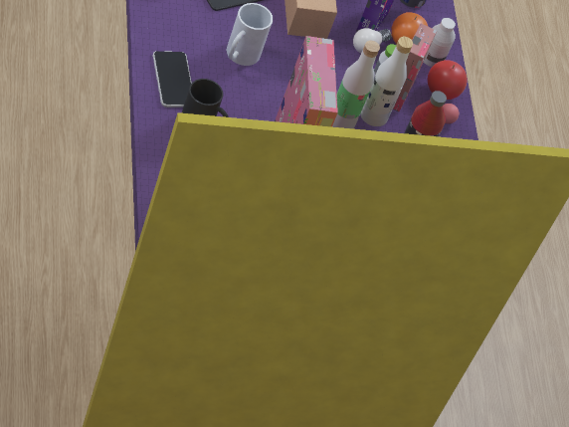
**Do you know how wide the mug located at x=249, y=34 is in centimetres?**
7

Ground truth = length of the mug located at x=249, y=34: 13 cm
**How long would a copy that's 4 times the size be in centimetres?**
52

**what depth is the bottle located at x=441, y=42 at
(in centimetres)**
393

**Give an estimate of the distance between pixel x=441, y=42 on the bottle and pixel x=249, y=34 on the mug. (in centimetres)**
43

